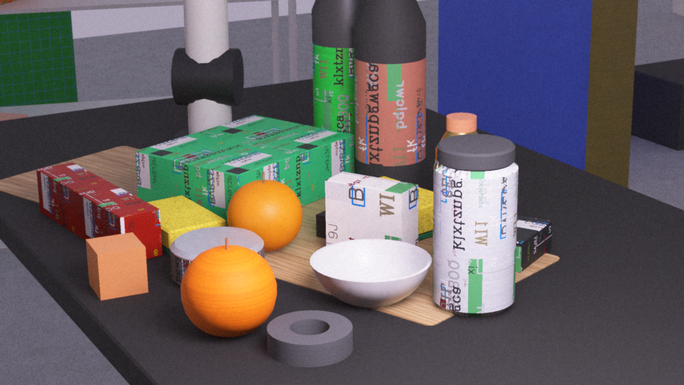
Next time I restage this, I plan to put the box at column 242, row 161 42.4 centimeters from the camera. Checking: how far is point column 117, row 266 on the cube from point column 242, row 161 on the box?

23.6 centimeters

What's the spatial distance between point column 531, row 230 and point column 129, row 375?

40.2 centimeters

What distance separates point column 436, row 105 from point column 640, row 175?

99.9 centimeters

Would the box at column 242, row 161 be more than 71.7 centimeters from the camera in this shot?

yes

